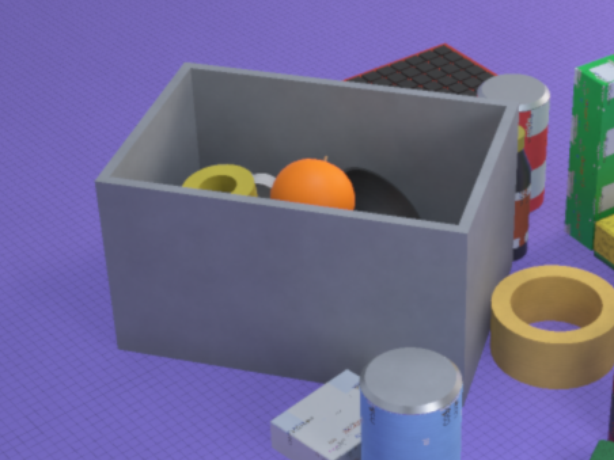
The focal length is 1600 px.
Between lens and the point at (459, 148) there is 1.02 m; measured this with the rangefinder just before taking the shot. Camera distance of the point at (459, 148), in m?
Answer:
1.02 m
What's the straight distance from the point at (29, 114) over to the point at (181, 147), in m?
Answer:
about 0.25 m
